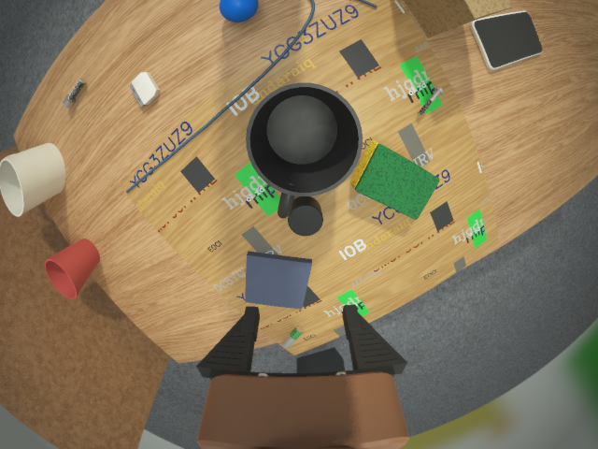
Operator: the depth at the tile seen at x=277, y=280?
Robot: ~33.1 centimetres.
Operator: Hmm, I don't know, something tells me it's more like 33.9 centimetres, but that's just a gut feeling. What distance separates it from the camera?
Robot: ~33.1 centimetres.
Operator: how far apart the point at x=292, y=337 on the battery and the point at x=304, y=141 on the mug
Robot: ~30.2 centimetres.
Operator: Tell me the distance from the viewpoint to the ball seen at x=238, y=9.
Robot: ~16.8 centimetres.
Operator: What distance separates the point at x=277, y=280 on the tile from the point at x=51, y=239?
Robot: ~47.7 centimetres.
